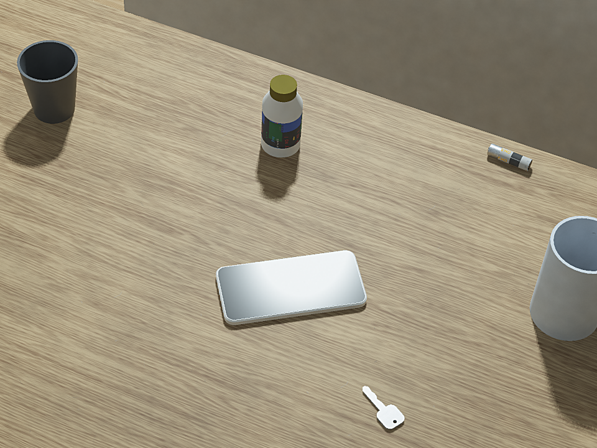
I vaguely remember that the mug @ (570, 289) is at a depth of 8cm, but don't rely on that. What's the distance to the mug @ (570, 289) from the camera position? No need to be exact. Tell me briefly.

It's 129cm away.

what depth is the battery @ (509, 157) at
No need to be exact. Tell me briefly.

Approximately 150cm.

